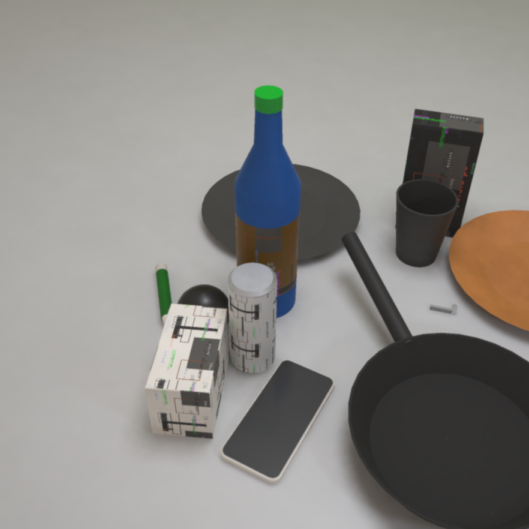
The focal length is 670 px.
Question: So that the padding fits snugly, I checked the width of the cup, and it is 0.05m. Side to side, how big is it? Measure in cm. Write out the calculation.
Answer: True size ≈ 5.0 cm (your figure)
Answer: 5.0 cm
